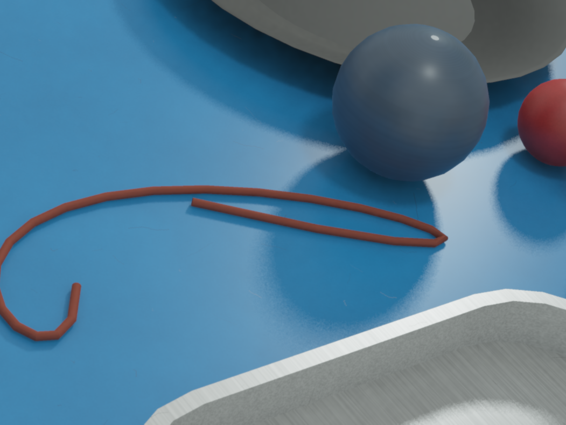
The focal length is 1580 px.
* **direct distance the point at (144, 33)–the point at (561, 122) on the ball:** 0.193 metres
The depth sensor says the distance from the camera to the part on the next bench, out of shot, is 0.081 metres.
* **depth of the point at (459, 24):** 0.8 metres
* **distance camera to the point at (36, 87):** 0.668 metres
